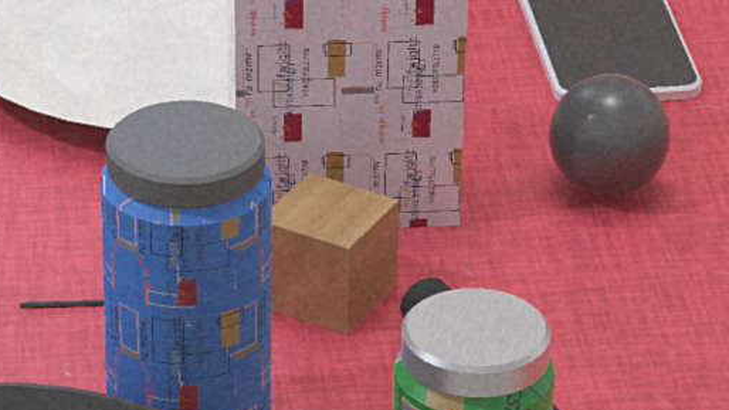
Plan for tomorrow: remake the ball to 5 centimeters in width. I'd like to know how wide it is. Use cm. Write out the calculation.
Distance ~ 166.7 cm
Edges: (566, 178), (652, 93)
Size in pixels = sqrt((652 - 566)**2 + (178 - 93)**2) = 121 px
Focal length ~ 3540 px
Actual size = distance * size in pixels / focal length = 166.7 * 121 / 3540 = 5.7 cm
